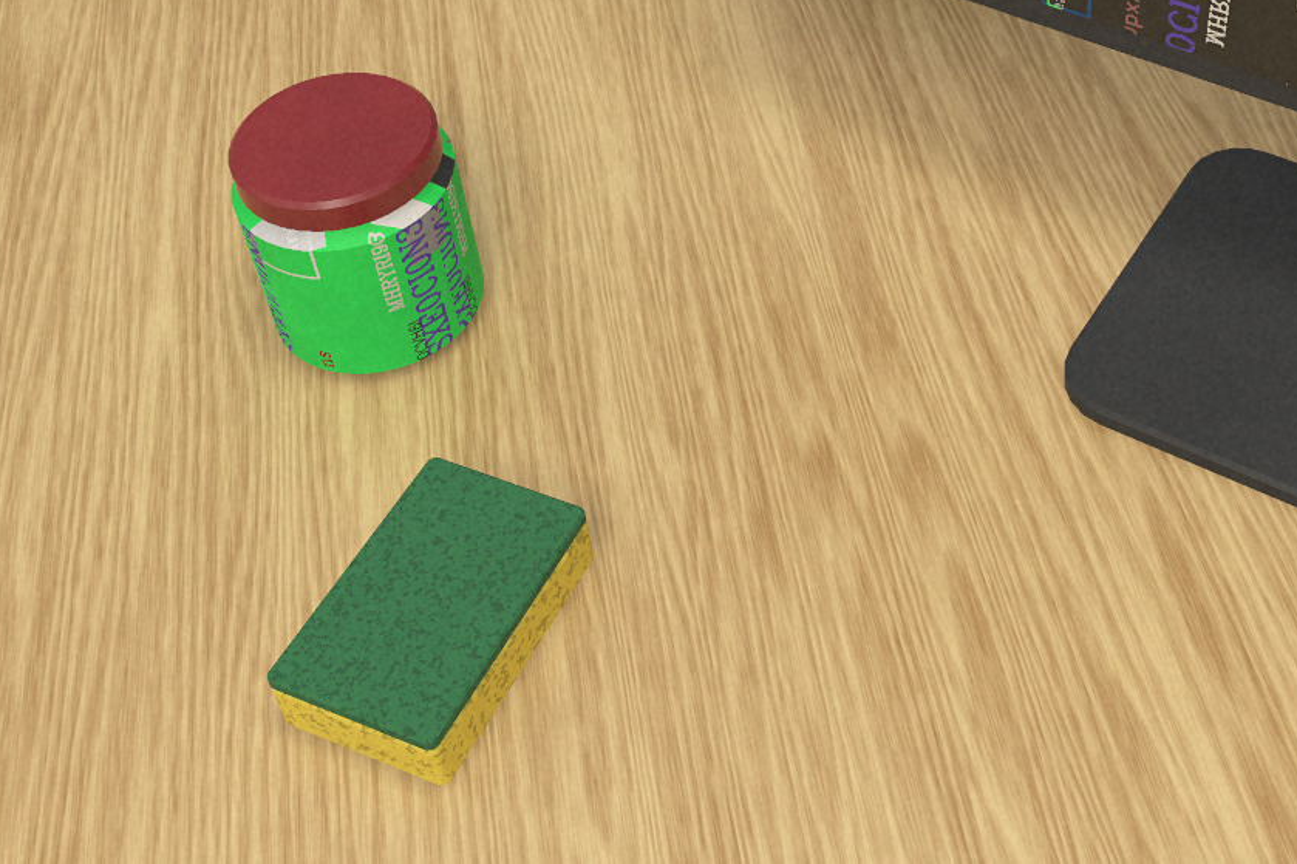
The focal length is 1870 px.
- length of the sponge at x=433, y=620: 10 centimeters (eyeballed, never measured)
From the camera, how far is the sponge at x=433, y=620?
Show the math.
Real size ≈ 10.3 cm
Edges: (346, 747), (515, 484)
Size in pixels = √((515 − 346)² + (747 − 484)²) = 313 px
Distance from the camera = focal length × real size / size in pixels = 1870 × 10.3 / 313 = 61.5 cm
